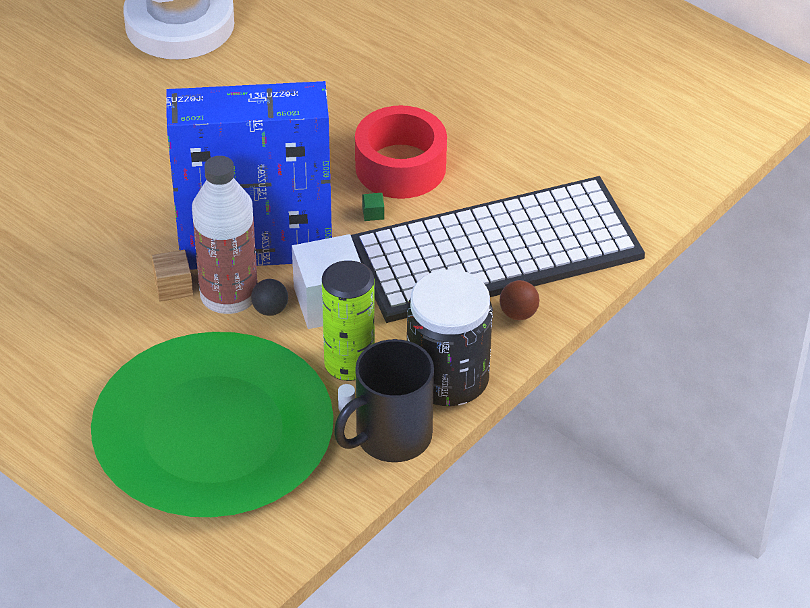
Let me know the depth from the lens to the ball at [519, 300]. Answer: Approximately 228 centimeters.
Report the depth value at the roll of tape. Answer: Approximately 240 centimeters.
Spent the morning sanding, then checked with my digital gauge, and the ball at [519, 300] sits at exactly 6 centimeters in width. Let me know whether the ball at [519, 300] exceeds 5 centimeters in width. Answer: Yes.
